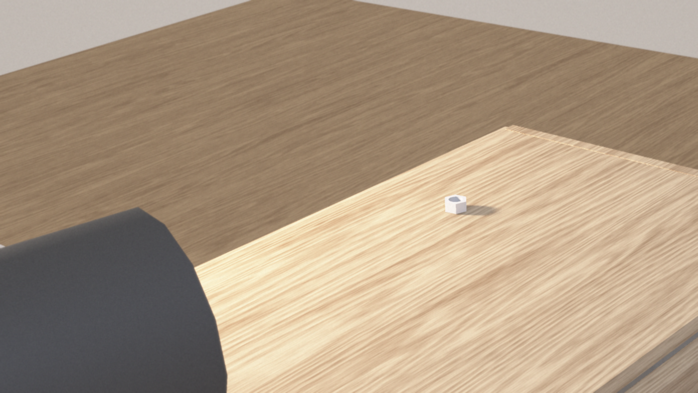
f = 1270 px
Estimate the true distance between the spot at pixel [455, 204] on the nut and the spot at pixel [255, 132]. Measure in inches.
Roughly 161 inches in a straight line.

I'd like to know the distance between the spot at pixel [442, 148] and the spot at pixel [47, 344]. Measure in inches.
~167 inches

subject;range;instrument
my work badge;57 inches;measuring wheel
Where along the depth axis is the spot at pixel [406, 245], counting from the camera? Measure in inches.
Around 29 inches.

